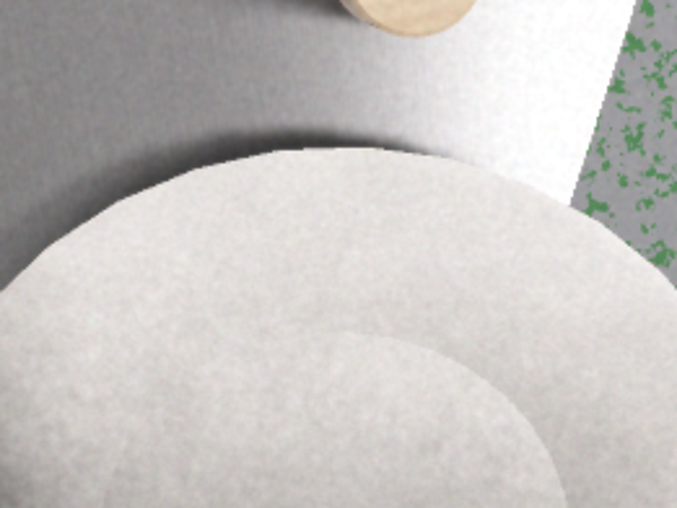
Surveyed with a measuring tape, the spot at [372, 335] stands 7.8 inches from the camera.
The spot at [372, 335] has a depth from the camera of 7.8 inches.
